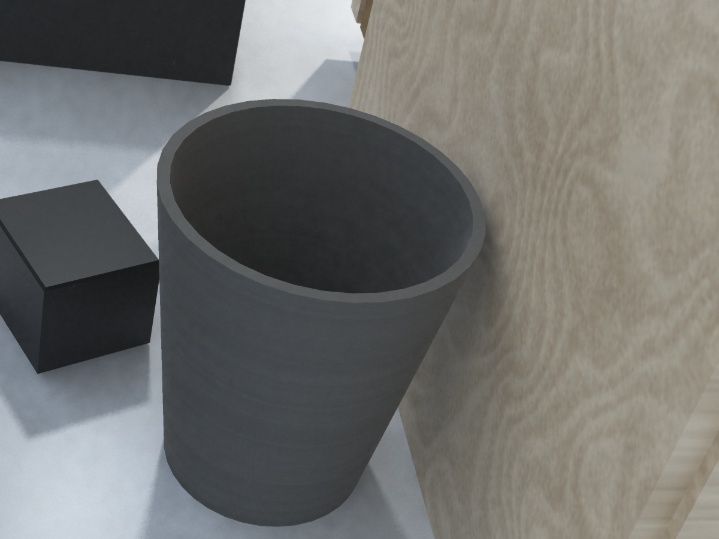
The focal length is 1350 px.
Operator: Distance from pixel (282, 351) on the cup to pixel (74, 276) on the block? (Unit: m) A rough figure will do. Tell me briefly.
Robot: ~0.09 m
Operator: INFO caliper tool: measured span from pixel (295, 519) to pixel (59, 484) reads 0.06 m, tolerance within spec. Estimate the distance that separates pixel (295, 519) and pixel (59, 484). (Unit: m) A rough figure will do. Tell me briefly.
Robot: Straight line: 0.06 m.
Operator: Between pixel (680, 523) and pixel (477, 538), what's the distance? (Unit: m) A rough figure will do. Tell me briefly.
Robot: 0.09 m
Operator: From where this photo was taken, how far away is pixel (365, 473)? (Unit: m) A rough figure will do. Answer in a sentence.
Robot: The camera is 0.36 m from pixel (365, 473).
